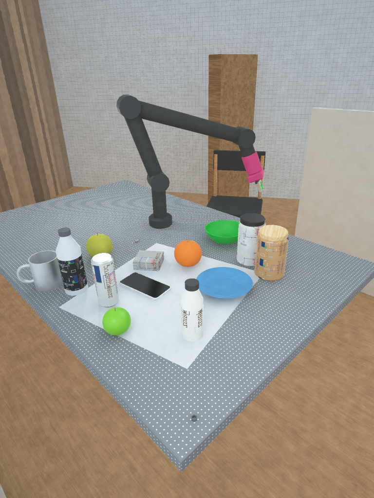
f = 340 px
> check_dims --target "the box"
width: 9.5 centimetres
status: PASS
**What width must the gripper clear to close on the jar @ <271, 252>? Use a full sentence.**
In reality, the jar @ <271, 252> is 8.8 centimetres wide.

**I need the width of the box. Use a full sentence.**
The true width of the box is 9.5 centimetres.

